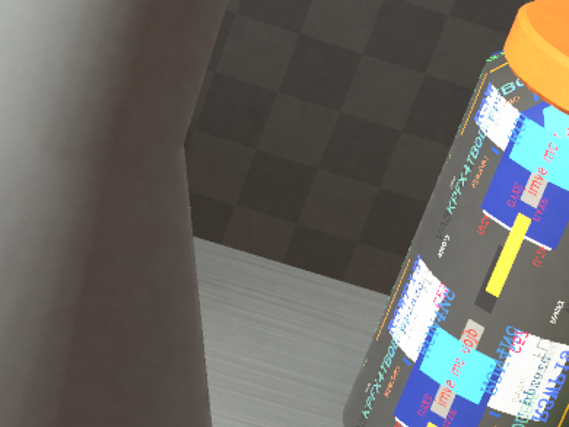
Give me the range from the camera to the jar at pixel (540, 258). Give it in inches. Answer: Somewhere near 27.6 in.
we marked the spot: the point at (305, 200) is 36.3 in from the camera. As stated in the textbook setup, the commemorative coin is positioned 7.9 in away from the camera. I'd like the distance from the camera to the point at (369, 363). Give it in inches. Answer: 29.6 in.
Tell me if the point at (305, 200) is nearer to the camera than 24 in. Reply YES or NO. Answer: NO.
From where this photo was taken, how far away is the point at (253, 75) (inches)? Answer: That's 35.4 in.
